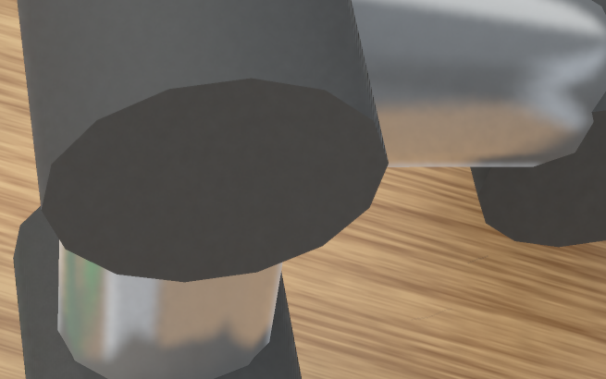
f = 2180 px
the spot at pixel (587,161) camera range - 83 cm
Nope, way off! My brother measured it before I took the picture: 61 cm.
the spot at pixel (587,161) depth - 61 cm
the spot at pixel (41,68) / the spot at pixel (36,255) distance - 13 cm
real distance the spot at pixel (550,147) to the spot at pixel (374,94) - 13 cm
